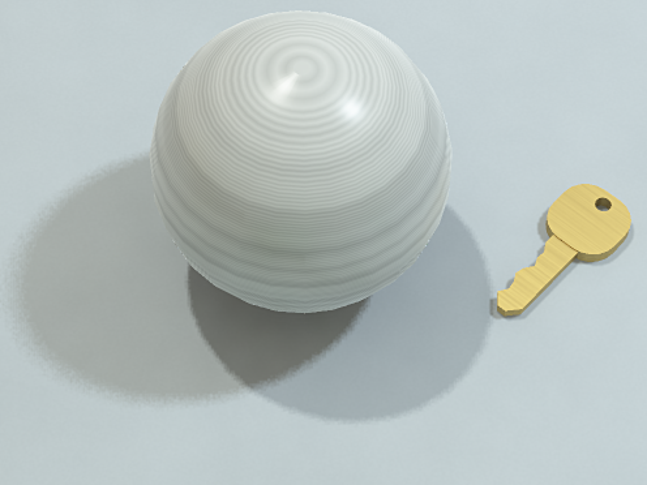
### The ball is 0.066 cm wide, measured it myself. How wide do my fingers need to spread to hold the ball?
I think there's been a mix-up: it looks like 6.5 cm, not 0.066 cm.

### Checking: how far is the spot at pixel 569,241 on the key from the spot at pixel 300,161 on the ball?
roughly 8.7 cm

